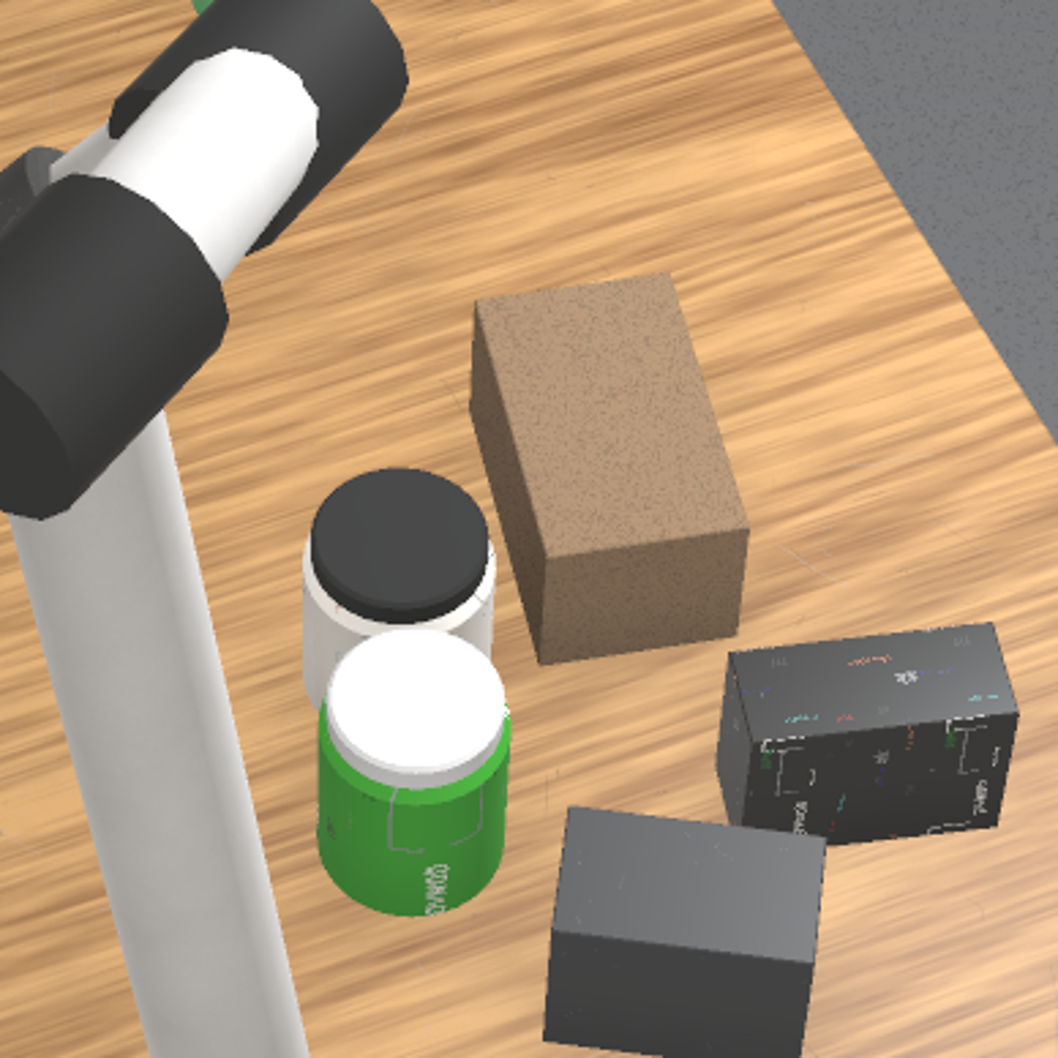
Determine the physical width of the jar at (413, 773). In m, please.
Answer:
0.08 metres
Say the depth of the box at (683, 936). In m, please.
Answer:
2 metres
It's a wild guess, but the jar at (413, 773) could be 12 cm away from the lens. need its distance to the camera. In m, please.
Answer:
2.02 metres
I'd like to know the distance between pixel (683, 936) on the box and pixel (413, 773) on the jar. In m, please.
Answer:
0.13 metres
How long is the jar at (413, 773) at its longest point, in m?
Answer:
0.12 metres
